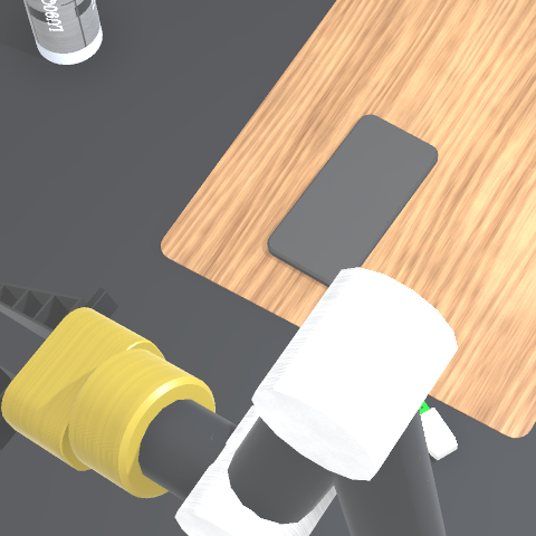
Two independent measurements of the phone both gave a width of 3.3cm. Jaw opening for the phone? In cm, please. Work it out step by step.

Actual size = 3.3 cm (your figure)
There's nothing to calculate: the width is 3.3 cm.
